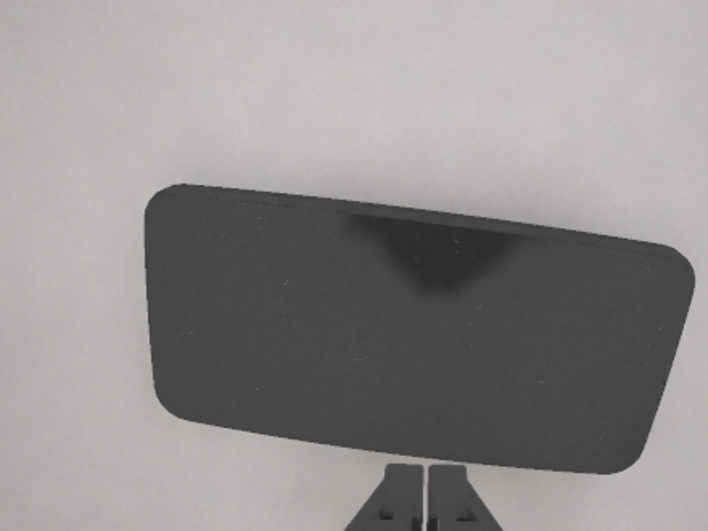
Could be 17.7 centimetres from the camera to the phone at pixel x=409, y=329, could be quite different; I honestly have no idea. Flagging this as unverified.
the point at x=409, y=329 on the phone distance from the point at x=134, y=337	9.3 centimetres
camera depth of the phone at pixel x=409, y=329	16.5 centimetres
